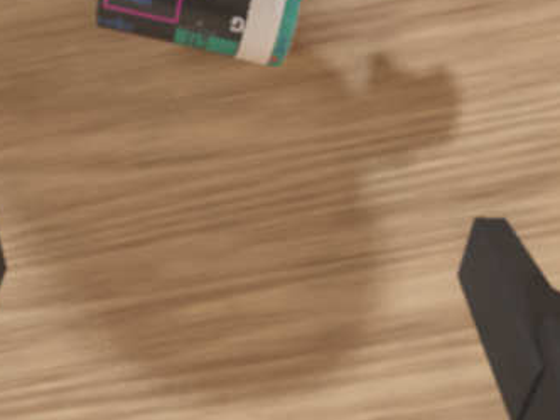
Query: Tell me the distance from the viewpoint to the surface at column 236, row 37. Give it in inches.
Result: 7.9 in
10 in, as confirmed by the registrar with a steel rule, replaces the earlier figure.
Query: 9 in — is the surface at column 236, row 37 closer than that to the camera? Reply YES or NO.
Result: NO
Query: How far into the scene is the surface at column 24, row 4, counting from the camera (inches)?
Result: 10.9 in
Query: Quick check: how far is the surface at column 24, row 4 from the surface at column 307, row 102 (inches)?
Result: 5.3 in
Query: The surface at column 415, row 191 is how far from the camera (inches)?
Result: 13.4 in
